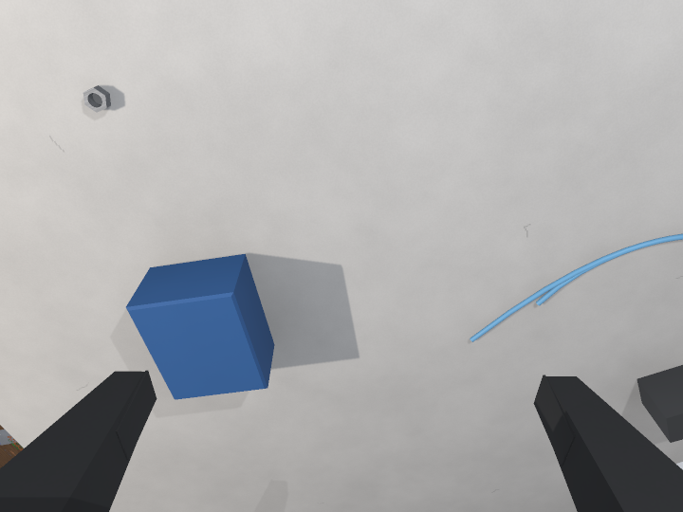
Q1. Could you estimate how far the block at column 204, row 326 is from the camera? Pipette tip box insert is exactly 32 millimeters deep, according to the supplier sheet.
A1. 234 millimeters

